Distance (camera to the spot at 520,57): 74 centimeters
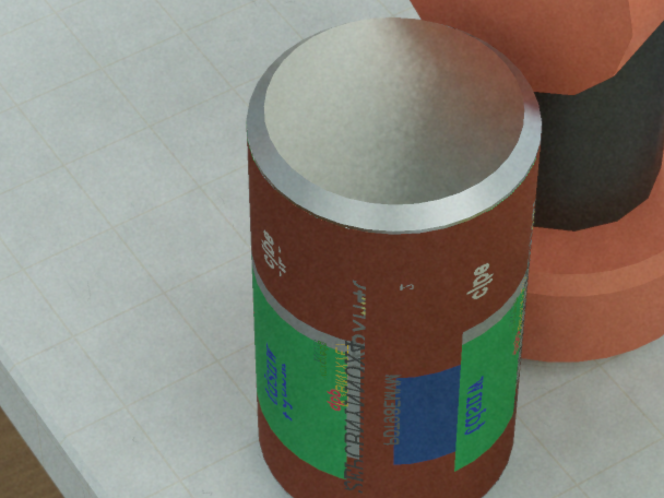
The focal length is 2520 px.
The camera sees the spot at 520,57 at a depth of 74 centimeters.
